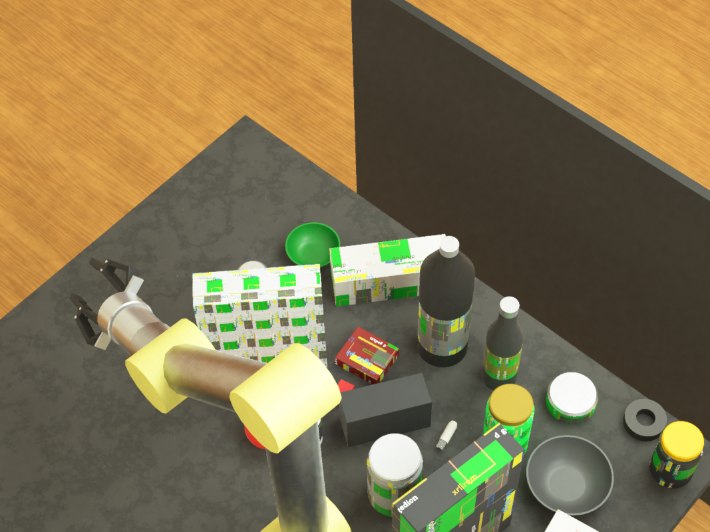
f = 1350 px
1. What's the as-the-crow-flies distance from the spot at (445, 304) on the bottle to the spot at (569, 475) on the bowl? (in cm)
~35 centimetres.
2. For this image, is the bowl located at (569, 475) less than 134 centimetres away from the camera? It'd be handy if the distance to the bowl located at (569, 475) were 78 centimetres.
No.
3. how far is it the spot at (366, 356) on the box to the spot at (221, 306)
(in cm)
~35 centimetres.
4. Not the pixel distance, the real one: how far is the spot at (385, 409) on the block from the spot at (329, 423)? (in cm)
~13 centimetres.
